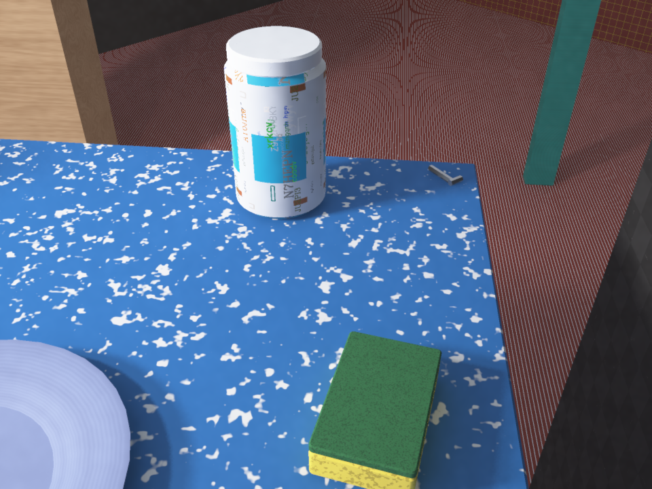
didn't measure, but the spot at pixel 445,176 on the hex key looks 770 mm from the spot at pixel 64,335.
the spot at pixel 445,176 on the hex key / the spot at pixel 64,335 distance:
375 mm
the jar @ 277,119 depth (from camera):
520 mm
